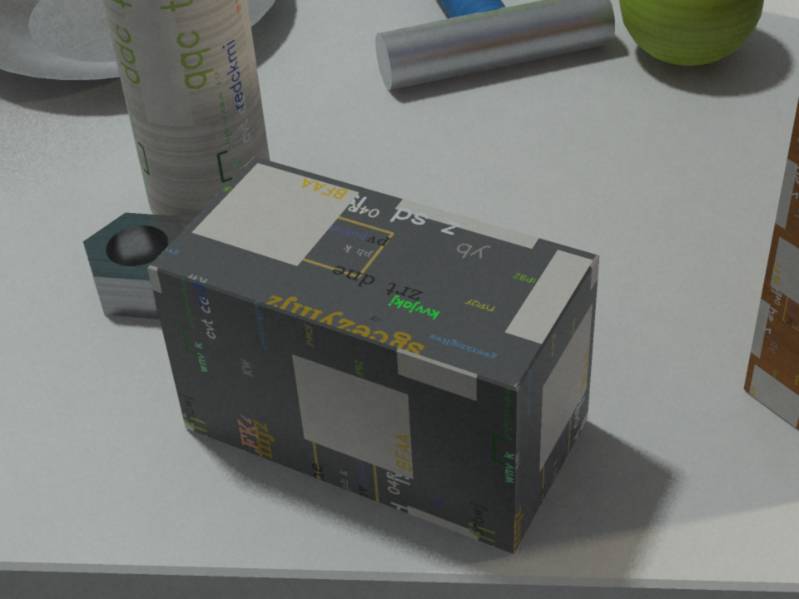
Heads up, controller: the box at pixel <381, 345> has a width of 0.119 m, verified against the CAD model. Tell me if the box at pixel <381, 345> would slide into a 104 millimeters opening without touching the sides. no
